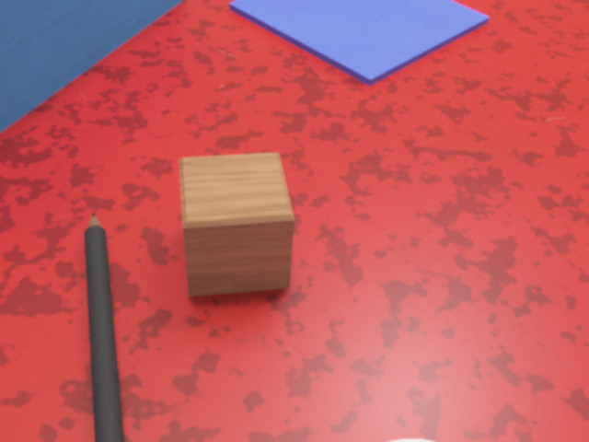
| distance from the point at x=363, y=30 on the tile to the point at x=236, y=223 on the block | 204 millimeters |
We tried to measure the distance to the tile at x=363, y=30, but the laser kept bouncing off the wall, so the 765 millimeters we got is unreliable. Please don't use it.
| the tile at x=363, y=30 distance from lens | 377 millimeters |
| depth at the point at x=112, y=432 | 188 millimeters |
